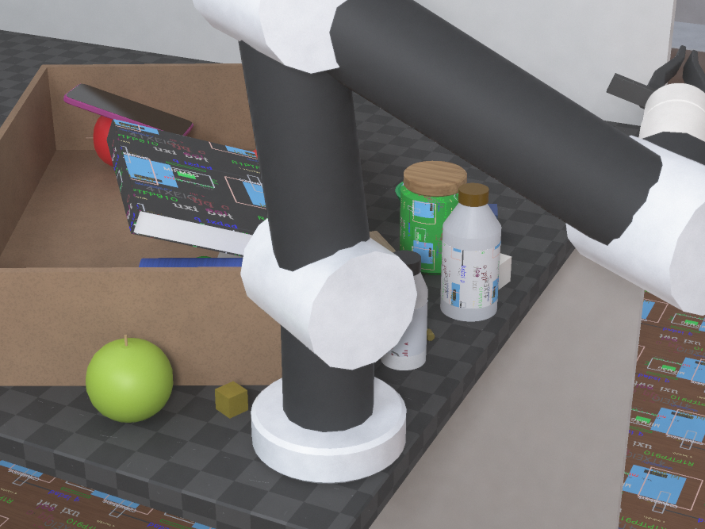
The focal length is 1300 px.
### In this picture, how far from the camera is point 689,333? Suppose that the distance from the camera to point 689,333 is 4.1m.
4.1m

